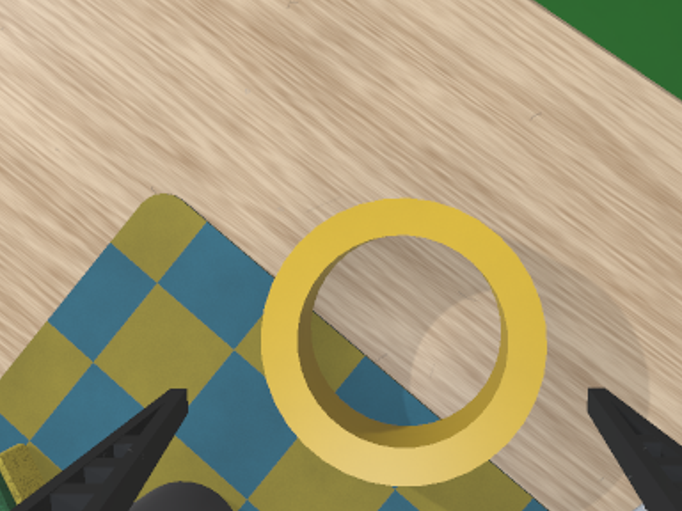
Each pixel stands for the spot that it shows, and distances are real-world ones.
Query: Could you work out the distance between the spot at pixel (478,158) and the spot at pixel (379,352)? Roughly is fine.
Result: Just about 9 cm.
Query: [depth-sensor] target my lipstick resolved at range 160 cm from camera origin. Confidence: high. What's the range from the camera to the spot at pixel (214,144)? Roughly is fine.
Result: It's 25 cm away.
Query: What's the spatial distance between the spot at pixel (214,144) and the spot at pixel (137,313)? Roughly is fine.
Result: Straight line: 8 cm.
